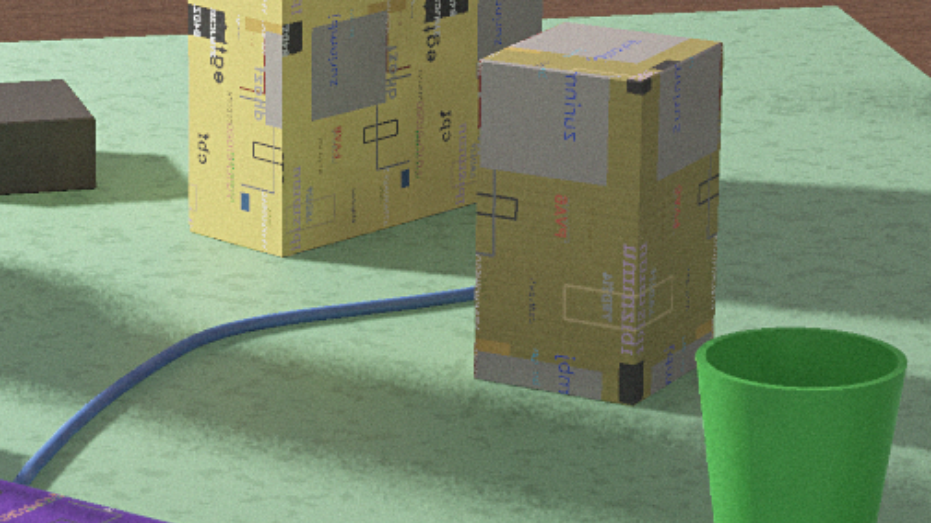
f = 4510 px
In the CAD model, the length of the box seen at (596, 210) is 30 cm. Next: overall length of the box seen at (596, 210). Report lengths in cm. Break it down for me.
True span ≈ 30.0 cm, as given
There's nothing to calculate: the length is 30.0 cm.
